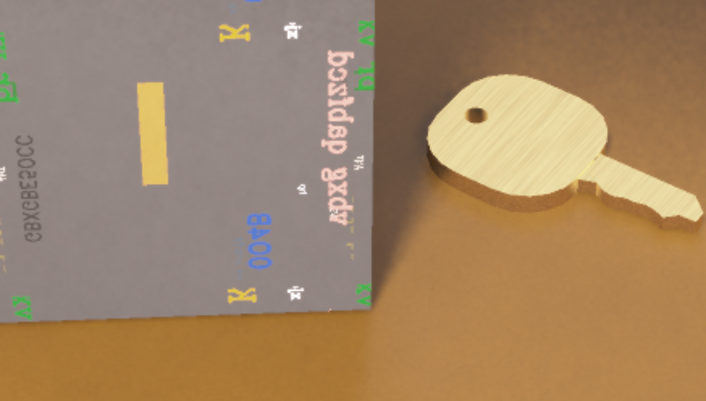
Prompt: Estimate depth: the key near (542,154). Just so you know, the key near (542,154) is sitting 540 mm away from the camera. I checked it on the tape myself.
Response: 540 mm.

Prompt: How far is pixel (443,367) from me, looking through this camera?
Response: 507 mm.

